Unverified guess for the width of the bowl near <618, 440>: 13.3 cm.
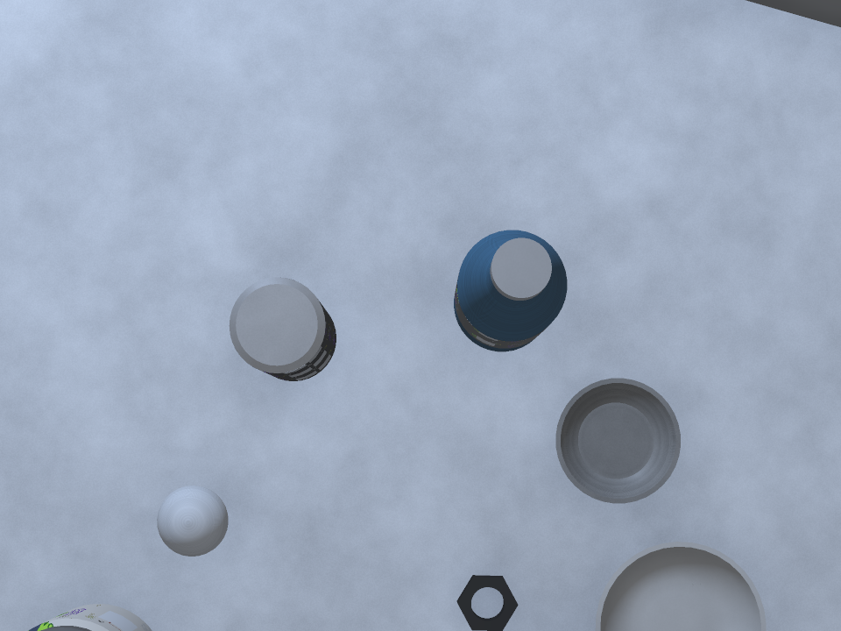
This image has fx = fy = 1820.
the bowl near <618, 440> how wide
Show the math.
Distance ~ 111.3 cm
Endpoints: (574, 396), (662, 485)
Size in pixels = sqrt((662 - 574)**2 + (485 - 396)**2) = 125 px
Real size = distance * size in pixels / focal length = 111.3 * 125 / 1820 = 7.6 cm
